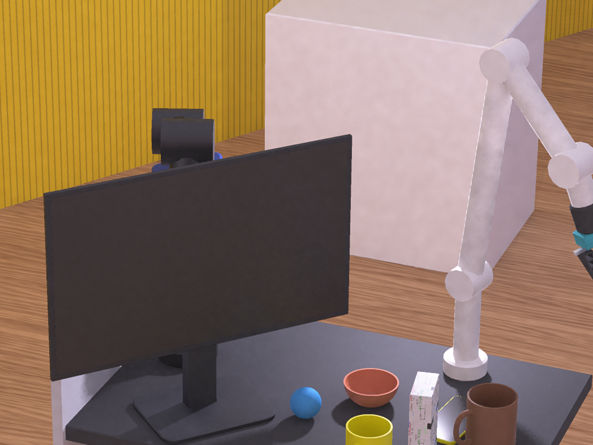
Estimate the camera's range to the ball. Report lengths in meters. 4.32
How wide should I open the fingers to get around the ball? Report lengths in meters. 0.06
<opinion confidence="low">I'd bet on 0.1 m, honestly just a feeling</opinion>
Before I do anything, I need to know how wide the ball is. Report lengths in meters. 0.06
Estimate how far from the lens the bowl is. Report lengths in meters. 4.44
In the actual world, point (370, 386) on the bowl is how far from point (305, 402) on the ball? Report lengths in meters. 0.17
